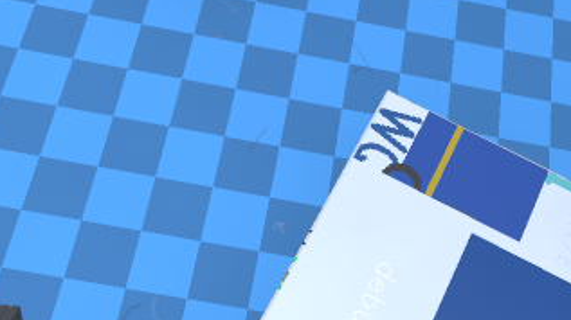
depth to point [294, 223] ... 25.5 cm.
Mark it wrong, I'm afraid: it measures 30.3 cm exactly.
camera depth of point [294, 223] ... 30.3 cm.
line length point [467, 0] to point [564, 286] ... 12.9 cm.
